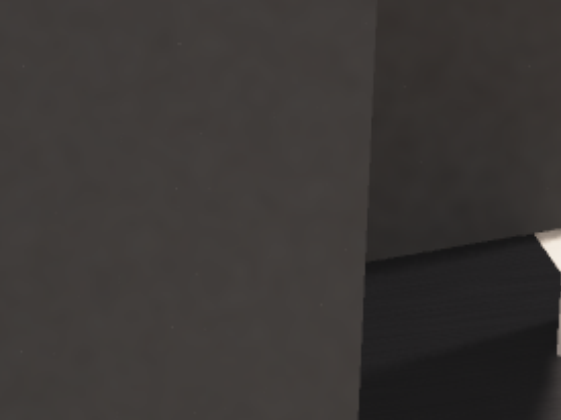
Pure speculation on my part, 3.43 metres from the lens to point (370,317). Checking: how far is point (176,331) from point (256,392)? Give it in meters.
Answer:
about 0.05 metres
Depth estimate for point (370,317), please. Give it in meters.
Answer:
about 2.48 metres
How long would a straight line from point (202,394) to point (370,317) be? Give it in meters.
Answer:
about 0.33 metres
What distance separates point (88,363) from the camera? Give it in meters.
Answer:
about 2.13 metres
